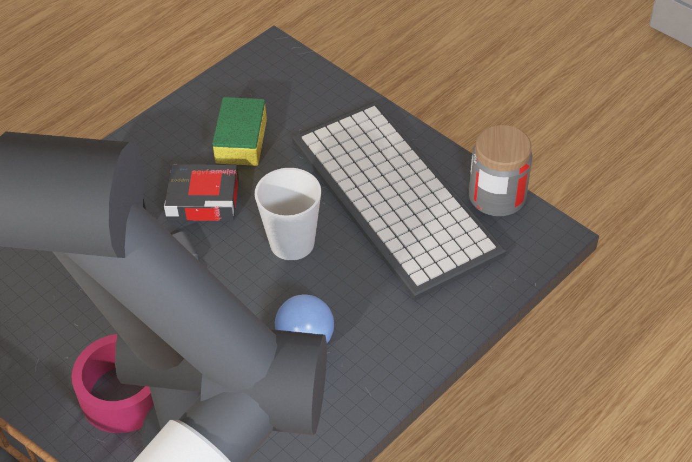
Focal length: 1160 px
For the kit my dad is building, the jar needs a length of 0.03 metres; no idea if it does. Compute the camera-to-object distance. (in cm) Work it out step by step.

Real span ≈ 11.2 cm
Endpoints: (495, 215), (506, 125)
Span in the image = √((506 − 495)² + (215 − 125)²) = 91 px
Depth = focal length × real span / span in the image = 1160 × 11.2 / 91 = 142.8 cm
